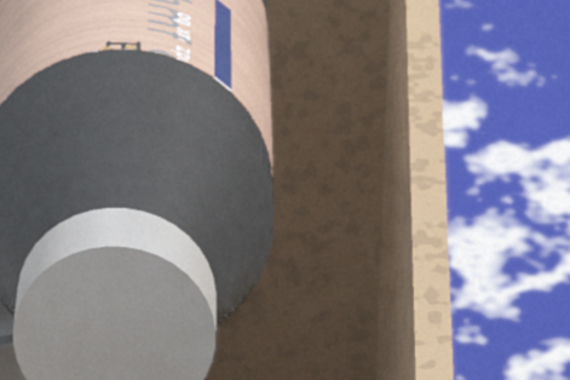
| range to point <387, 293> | 0.658 metres |
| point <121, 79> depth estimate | 0.541 metres |
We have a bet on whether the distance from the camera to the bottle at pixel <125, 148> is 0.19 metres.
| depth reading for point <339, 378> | 0.739 metres |
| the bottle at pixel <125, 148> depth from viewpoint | 0.531 metres |
